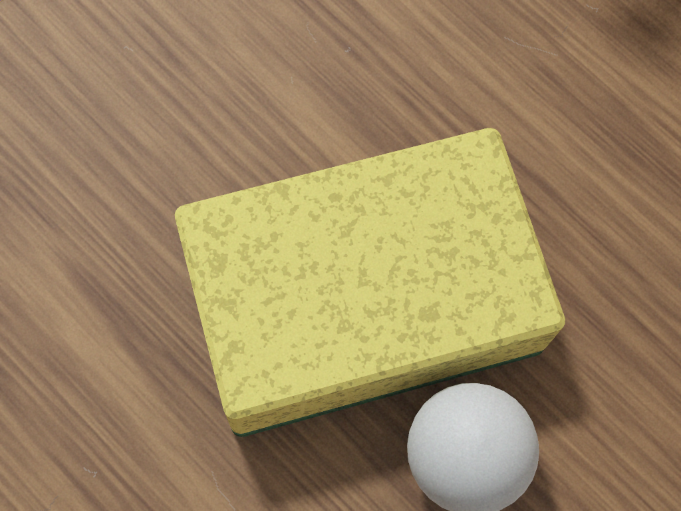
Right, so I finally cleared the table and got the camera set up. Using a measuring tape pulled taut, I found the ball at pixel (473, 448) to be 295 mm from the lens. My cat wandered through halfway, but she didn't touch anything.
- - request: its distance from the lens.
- 295 mm
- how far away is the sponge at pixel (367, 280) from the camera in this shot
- 311 mm
